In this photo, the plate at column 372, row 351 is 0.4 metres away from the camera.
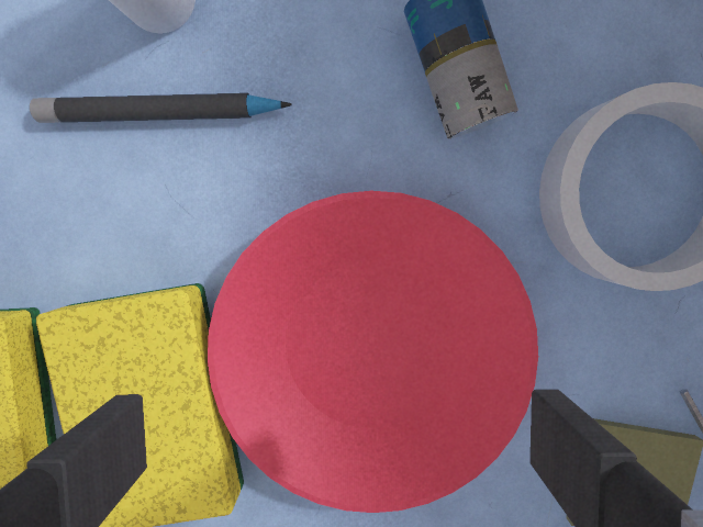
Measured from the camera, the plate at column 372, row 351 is 0.4 metres away.
